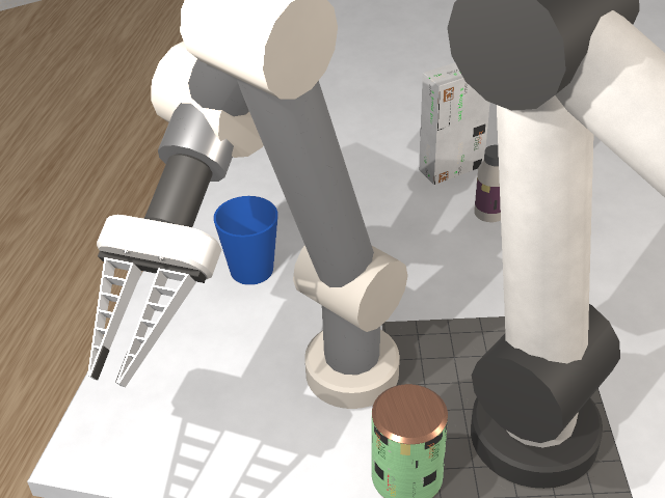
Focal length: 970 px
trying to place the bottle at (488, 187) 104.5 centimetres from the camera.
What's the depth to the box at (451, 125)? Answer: 133.2 centimetres
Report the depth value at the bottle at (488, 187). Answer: 128.5 centimetres
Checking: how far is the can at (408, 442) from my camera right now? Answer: 91.9 centimetres
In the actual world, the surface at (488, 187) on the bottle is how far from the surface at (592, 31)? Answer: 57.5 centimetres
